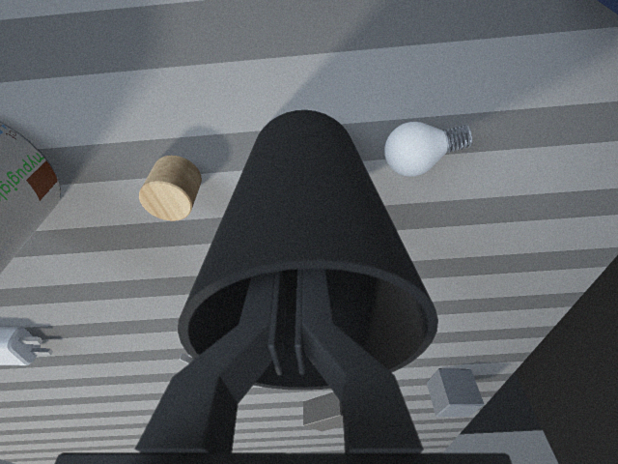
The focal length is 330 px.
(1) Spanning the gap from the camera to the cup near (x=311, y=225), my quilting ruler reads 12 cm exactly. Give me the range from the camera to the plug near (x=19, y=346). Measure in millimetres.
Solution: 402
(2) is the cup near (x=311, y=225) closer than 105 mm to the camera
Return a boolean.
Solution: False
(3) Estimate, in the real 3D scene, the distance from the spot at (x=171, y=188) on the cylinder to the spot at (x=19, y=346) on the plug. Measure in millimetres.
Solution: 359
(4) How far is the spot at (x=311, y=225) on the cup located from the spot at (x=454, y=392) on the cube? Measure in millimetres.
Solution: 511
